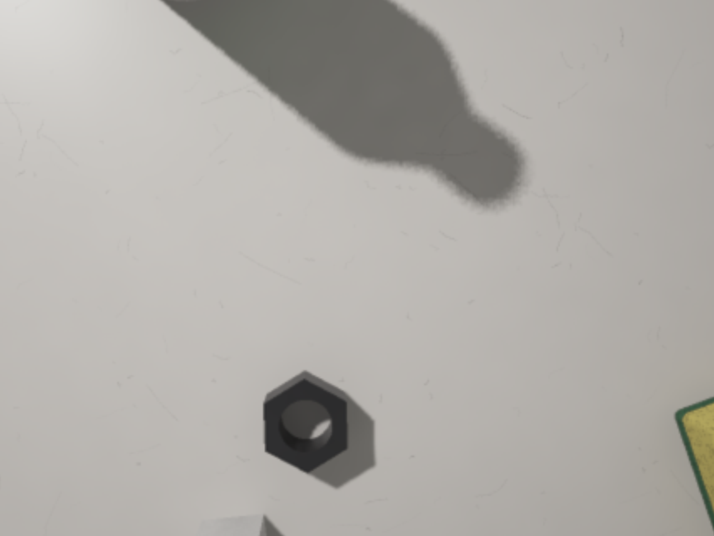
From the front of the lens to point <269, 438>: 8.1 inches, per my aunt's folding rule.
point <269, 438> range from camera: 8.1 inches.
